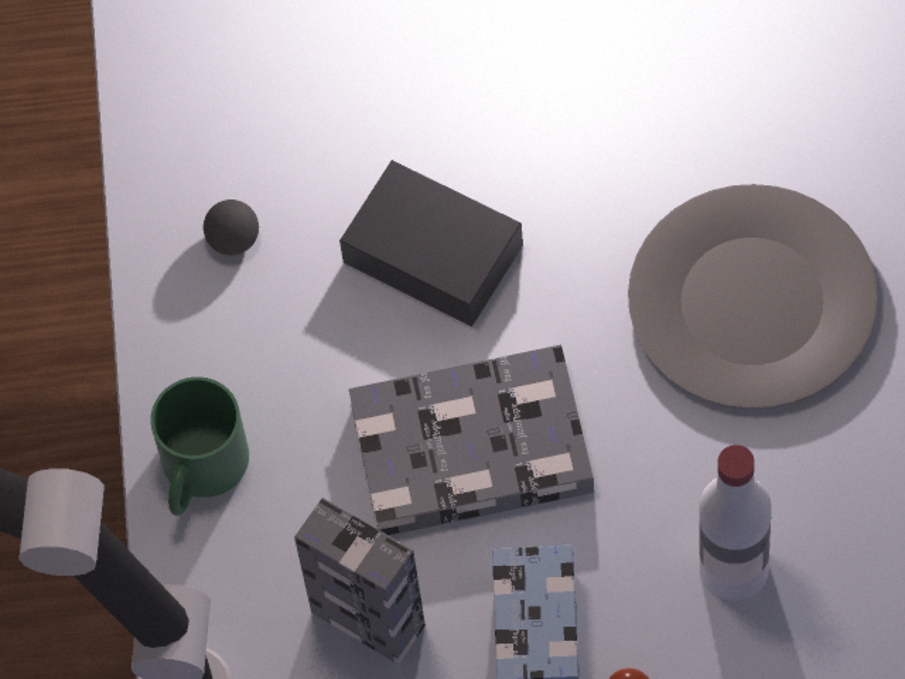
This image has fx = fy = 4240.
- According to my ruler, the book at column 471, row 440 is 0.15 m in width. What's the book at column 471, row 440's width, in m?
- 0.15 m wide.
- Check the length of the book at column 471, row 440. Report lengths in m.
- 0.21 m end to end.
